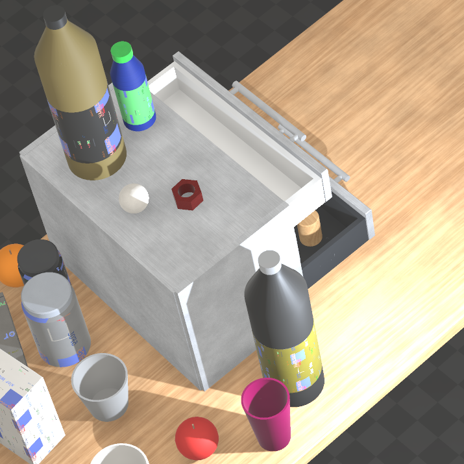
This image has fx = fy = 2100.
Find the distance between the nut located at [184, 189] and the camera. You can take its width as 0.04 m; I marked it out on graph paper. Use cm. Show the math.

Real size = 4.0 cm (given)
Edges: (174, 199), (200, 190)
Size in the image = √((200 − 174)² + (199 − 190)²) = 28 px
Distance = focal length × real size ÷ size in the image = 2100 × 4.0 ÷ 28 = 300.0 cm
